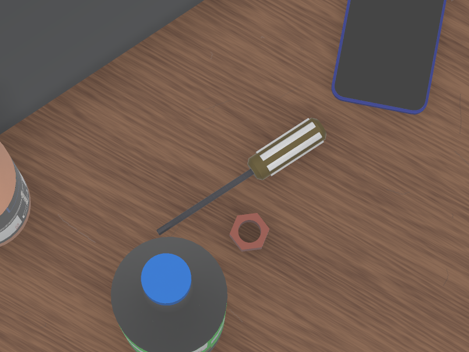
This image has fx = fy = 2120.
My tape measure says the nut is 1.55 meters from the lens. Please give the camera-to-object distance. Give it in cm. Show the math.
Depth = 155.0 cm (as stated)
There's nothing to calculate: the depth is 155.0 cm.
